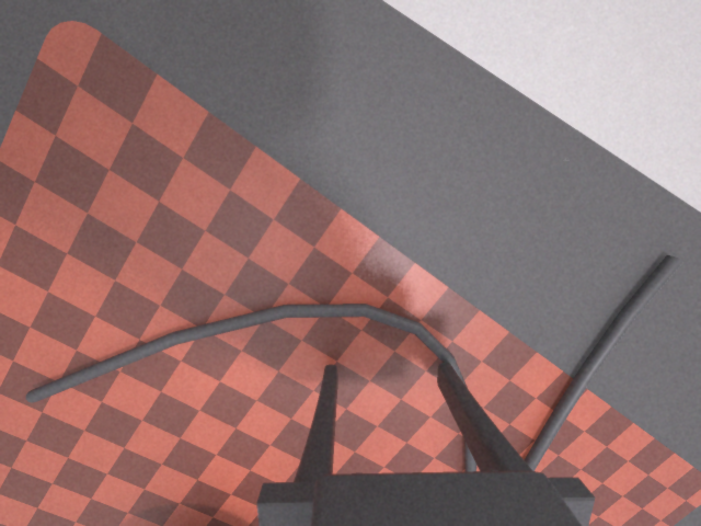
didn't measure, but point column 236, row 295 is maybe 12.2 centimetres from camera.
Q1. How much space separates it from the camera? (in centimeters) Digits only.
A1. 12.5

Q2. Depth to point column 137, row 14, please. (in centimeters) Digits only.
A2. 9.7

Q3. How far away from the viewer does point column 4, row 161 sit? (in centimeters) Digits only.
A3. 10.6

